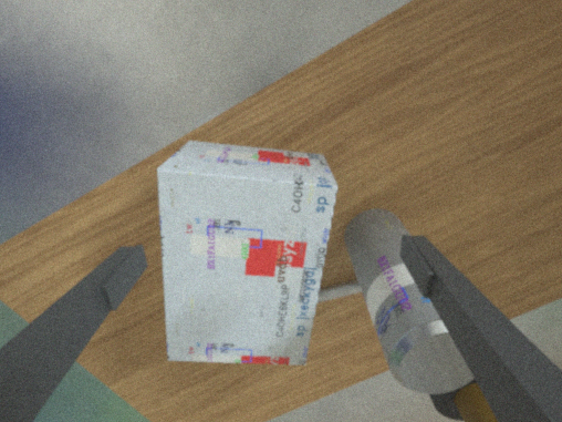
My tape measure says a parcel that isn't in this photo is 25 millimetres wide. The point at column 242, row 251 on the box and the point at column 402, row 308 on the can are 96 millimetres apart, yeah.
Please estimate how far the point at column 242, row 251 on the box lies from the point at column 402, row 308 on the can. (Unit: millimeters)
I get 96 millimetres.
